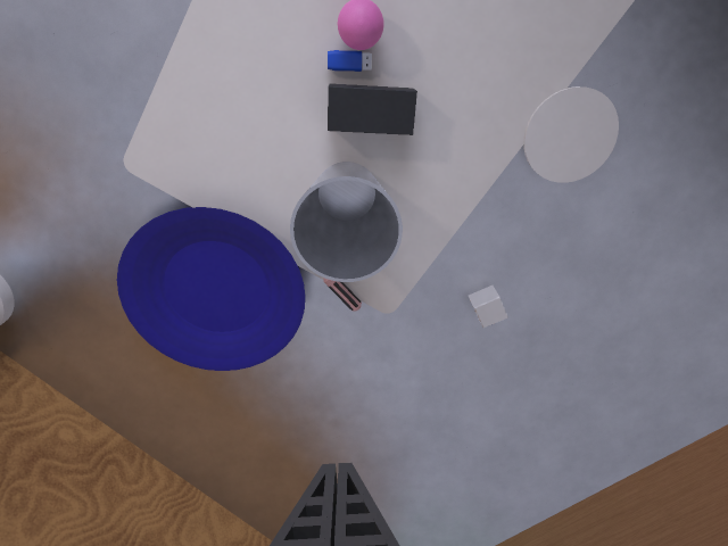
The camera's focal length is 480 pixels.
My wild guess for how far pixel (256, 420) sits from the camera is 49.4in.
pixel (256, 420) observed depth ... 24.4in.
